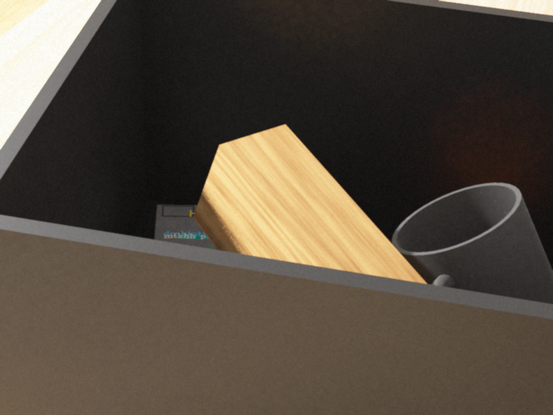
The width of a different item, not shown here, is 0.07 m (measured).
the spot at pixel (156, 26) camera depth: 0.74 m.
